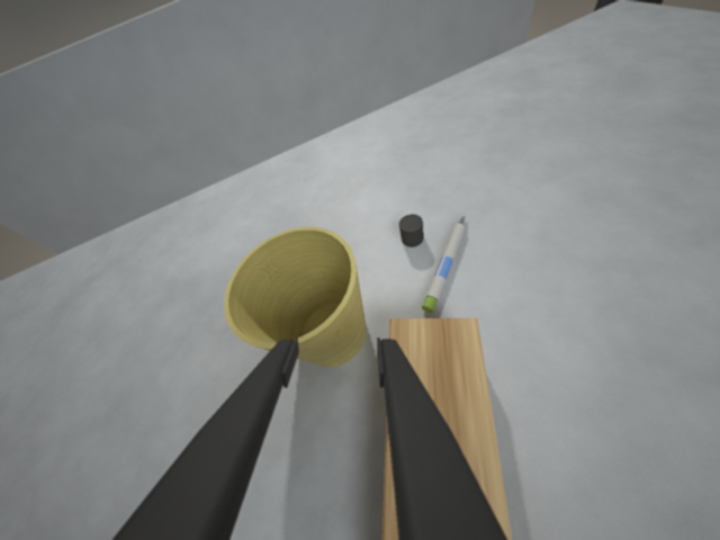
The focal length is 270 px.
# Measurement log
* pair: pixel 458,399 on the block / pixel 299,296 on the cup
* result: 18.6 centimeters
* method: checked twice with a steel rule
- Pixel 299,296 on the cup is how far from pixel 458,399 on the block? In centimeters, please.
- 18.6 centimeters
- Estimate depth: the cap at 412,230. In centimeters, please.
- Around 32.9 centimeters
